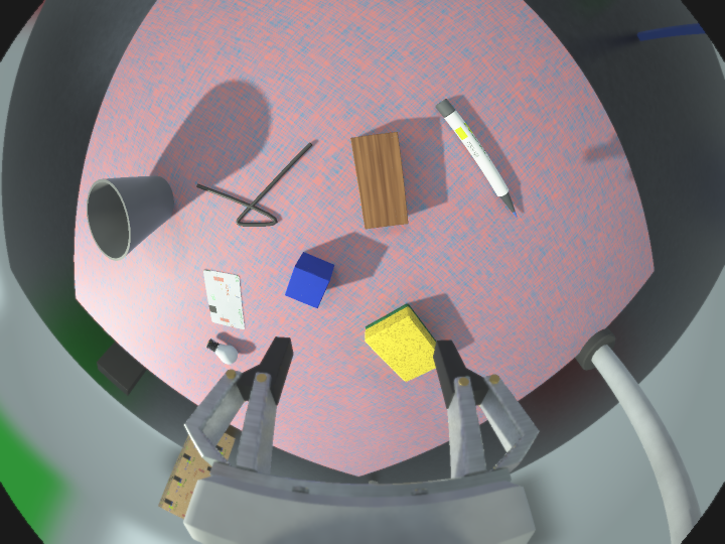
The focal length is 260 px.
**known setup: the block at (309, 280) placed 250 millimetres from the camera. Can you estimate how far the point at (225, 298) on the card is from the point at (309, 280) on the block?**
Taking depth into account, the point at (309, 280) on the block and the point at (225, 298) on the card are 144 millimetres apart.

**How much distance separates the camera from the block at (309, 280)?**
The camera sees the block at (309, 280) at a depth of 250 millimetres.

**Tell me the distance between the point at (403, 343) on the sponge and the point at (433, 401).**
A string stretched from the point at (403, 343) on the sponge to the point at (433, 401) would measure 182 millimetres.

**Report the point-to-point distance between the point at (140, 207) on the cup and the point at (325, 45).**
The point at (140, 207) on the cup and the point at (325, 45) are 238 millimetres apart.

